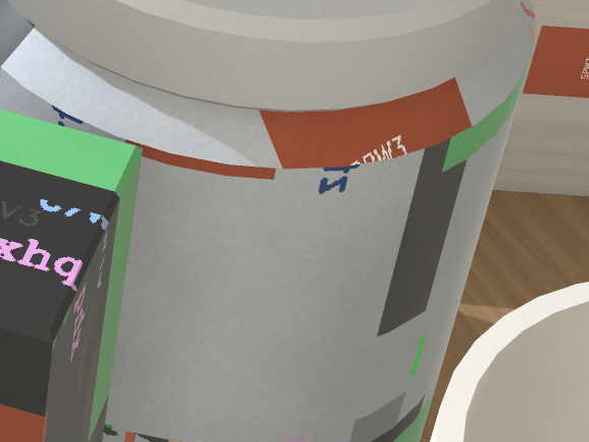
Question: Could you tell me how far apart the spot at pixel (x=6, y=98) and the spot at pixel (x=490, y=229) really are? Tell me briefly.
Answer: About 6 inches.

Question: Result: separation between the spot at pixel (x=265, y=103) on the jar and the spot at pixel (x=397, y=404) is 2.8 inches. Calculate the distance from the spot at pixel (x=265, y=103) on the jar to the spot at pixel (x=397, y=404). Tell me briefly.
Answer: Straight line: 2.8 inches.

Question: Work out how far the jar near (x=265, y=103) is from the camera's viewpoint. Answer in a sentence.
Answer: That's 10.1 inches.

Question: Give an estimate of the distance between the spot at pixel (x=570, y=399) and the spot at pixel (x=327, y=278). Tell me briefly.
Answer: Straight line: 1.5 inches.

